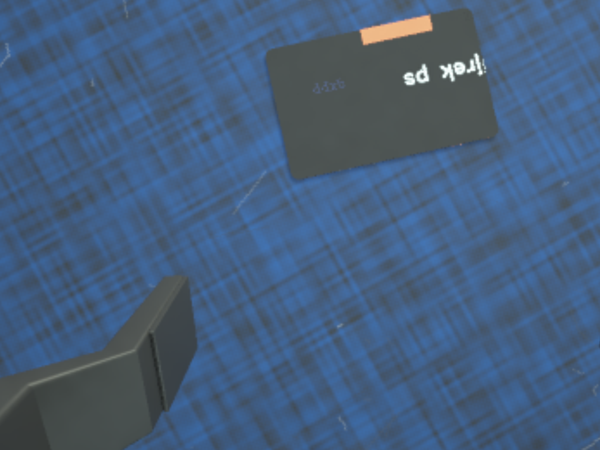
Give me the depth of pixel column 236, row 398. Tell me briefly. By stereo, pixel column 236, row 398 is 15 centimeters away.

From what you told me, 15 centimeters.

